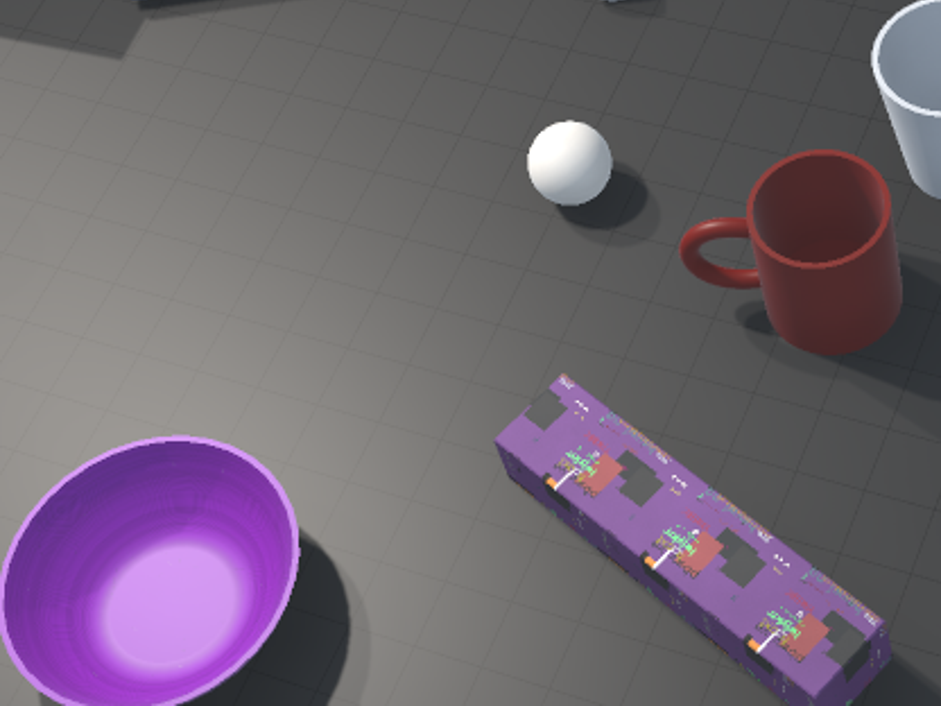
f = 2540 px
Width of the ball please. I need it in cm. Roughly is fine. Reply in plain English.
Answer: The ball has a width of 4 centimetres.
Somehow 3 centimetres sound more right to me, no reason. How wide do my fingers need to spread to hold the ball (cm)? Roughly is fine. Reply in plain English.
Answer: The width across the ball works out to 4 centimetres.
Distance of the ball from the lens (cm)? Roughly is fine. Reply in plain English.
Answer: Relative to the camera, the ball sits at a depth of 128 centimetres.
